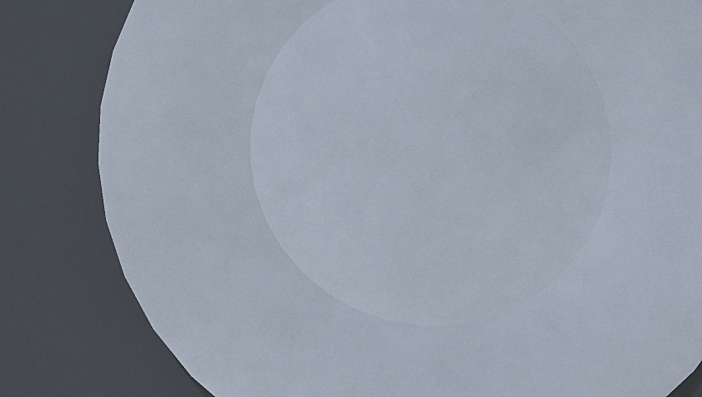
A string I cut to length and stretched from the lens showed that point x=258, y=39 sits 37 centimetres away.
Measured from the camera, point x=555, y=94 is 37 centimetres away.
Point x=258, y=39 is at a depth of 37 centimetres.
